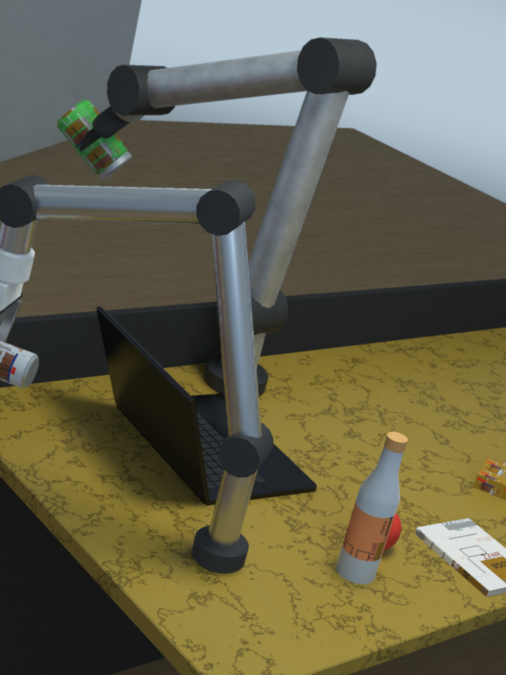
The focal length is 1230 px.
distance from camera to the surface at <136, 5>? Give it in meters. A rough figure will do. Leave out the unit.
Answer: 6.5
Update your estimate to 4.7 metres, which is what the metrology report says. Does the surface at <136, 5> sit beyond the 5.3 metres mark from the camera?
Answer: No.
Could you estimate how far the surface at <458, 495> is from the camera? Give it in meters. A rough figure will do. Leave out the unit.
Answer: 1.5
